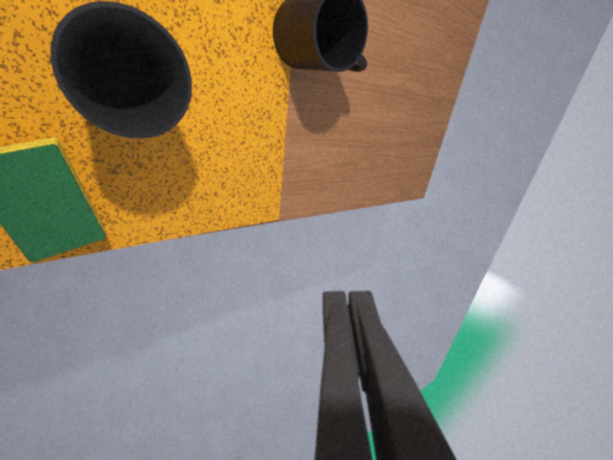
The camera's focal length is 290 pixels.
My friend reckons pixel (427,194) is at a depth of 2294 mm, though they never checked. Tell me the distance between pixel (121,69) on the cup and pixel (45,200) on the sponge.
139 mm
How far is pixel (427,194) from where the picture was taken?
2375 mm
